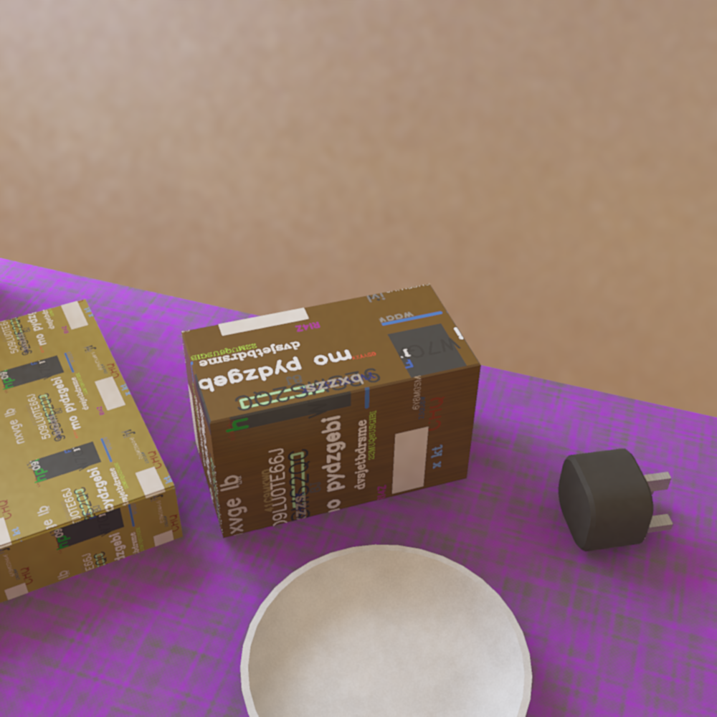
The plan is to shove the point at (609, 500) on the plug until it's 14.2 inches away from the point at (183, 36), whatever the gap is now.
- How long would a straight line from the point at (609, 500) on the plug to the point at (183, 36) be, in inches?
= 19
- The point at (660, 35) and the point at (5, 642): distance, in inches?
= 20.2
